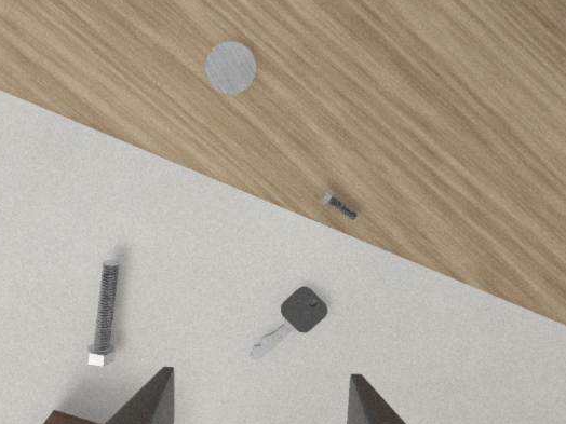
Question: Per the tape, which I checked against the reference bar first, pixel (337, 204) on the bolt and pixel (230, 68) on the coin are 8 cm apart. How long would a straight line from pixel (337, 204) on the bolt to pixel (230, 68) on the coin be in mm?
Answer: 80 millimeters

